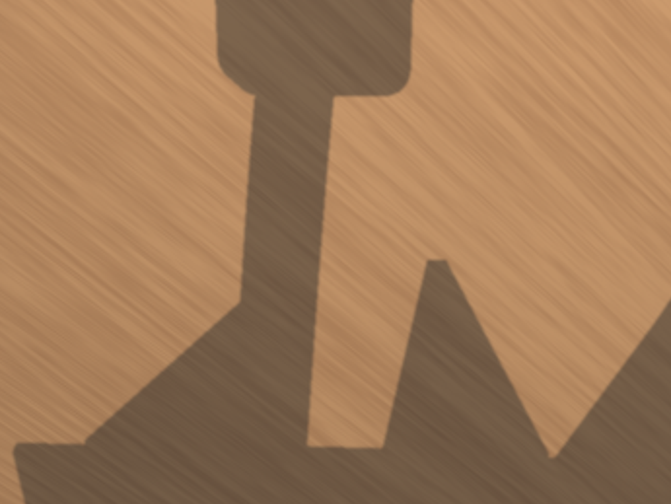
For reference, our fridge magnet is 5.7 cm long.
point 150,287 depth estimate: 34 cm
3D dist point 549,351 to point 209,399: 13 cm
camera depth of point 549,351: 34 cm
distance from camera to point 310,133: 30 cm
